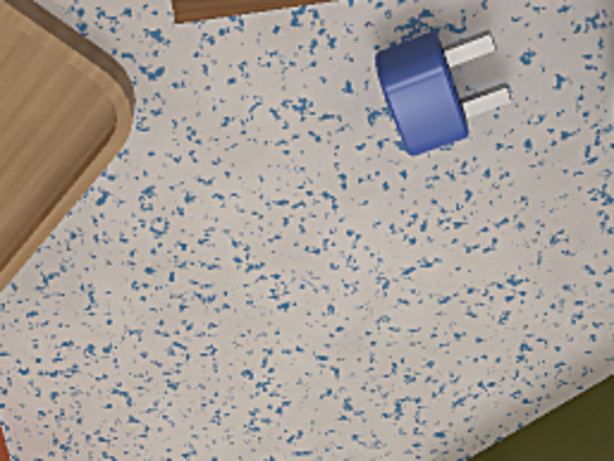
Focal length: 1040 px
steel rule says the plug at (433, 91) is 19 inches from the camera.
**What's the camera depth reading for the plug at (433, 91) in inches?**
19

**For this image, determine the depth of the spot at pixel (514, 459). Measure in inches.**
25.4

